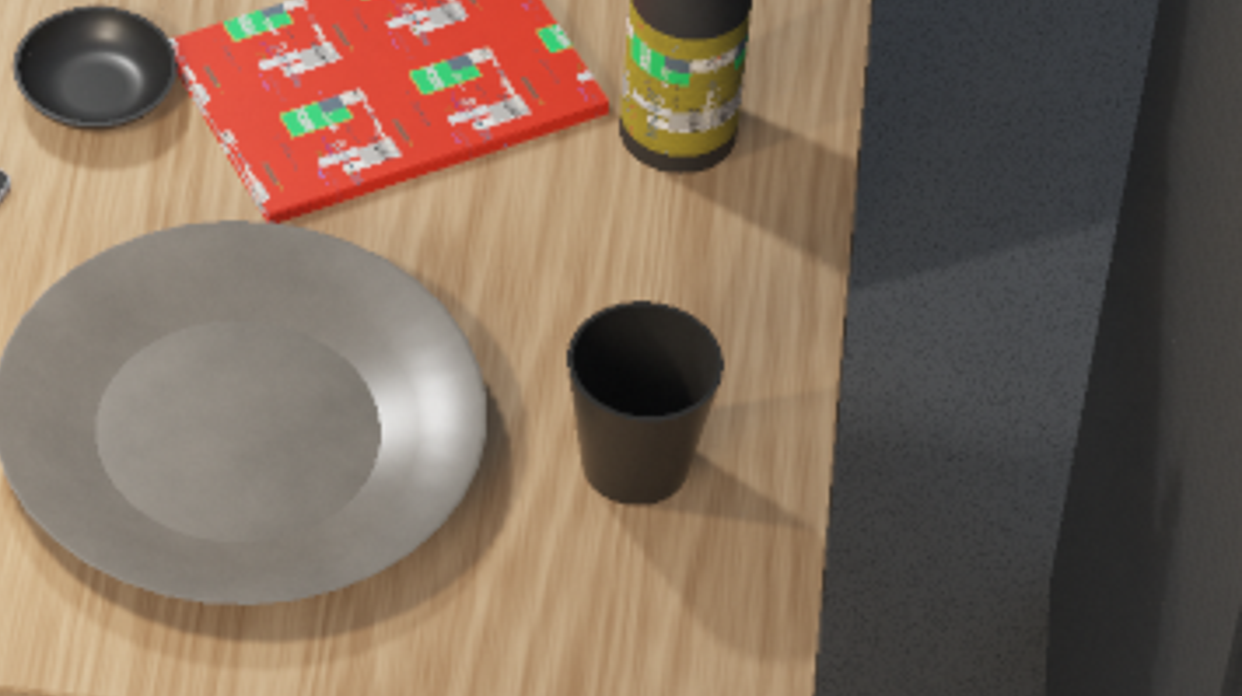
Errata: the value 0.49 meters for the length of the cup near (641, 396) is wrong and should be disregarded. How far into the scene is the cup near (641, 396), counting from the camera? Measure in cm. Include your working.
Actual size: about 10.8 cm
Edge pixels: (645, 302), (645, 505)
Size in the image = 505 - 302 = 203 px
Focal length: about 5760 px
Depth = focal length * actual size / size in the image = 5760 * 10.8 / 203 = 306.4 cm
